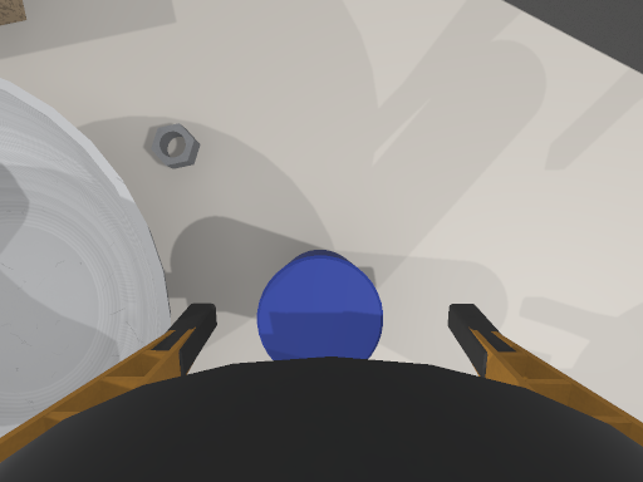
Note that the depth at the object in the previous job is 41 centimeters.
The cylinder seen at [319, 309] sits 11 centimeters from the camera.
